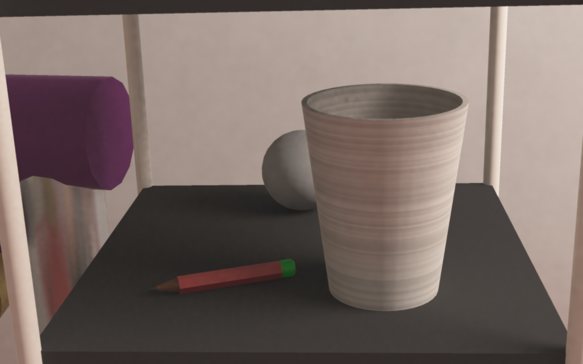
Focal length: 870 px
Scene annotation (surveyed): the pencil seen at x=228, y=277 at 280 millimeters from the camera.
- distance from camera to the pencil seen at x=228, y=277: 280 millimeters
